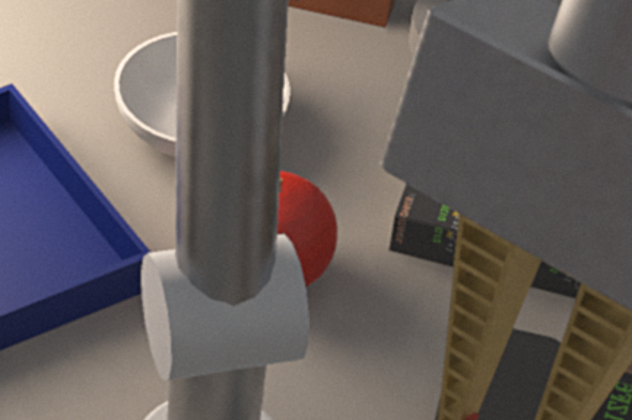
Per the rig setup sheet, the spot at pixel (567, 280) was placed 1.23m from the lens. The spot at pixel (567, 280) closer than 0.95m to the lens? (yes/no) no
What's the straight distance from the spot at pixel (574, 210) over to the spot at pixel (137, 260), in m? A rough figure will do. 0.61
